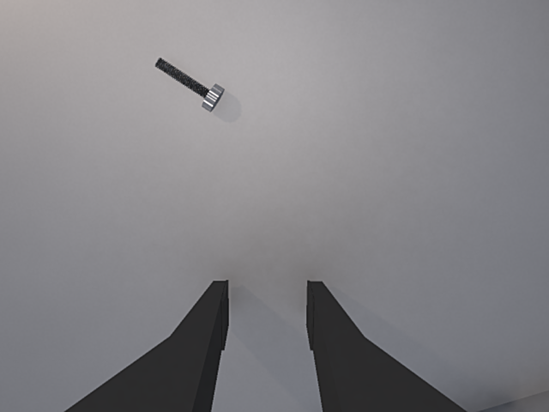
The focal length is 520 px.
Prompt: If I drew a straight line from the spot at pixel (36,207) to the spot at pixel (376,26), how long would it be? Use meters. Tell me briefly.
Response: Straight line: 0.106m.

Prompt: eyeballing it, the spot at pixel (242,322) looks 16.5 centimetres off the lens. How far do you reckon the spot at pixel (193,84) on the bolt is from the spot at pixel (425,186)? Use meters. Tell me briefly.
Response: approx 0.069m

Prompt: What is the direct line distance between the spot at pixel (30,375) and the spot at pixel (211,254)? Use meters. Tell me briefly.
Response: About 0.068m, straight-line.

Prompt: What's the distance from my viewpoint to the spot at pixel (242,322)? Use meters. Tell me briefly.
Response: 0.154m.

